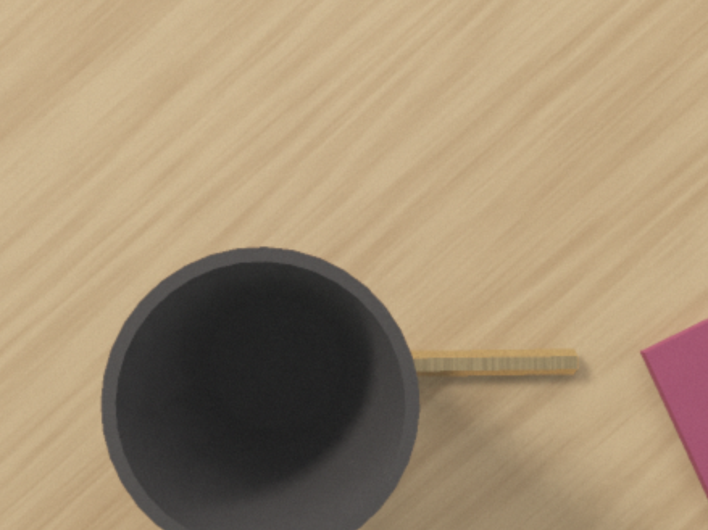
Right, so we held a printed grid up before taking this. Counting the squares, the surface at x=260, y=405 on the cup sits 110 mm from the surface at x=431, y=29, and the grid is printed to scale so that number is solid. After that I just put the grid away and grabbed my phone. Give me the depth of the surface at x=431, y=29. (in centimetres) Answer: approx. 24.9cm
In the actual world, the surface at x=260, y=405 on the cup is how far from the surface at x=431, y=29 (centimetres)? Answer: 11cm
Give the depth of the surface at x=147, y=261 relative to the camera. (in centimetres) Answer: approx. 24.4cm
